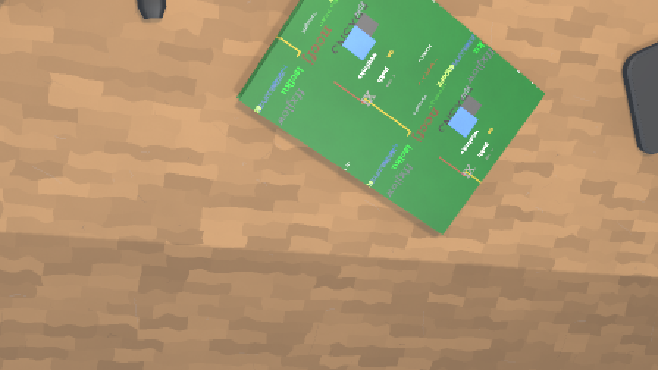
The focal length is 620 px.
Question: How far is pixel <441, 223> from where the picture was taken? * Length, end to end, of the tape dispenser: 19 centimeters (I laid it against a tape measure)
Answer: ~43.4 centimeters

